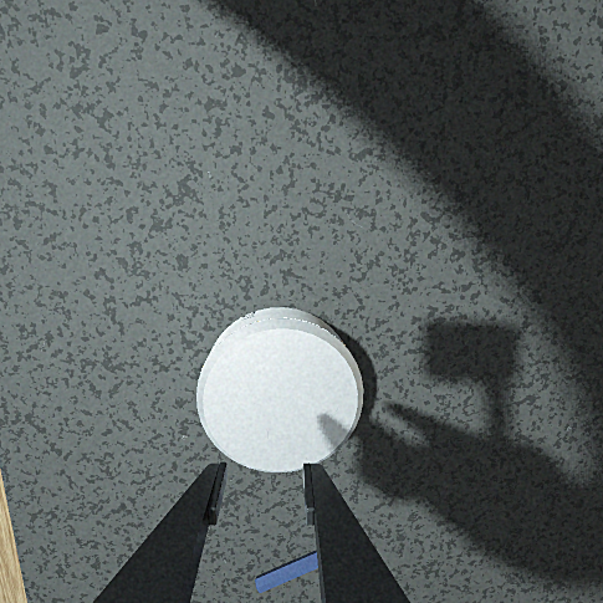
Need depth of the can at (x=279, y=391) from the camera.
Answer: Roughly 16 centimeters from the viewpoint.
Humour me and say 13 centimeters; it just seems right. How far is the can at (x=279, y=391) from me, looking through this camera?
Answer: 16 centimeters, roughly.
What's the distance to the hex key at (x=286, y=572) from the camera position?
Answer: About 22 centimeters from the camera.
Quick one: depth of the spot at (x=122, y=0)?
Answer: 15 centimeters, roughly.
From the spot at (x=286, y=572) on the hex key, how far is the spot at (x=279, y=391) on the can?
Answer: Roughly 15 centimeters in a straight line.
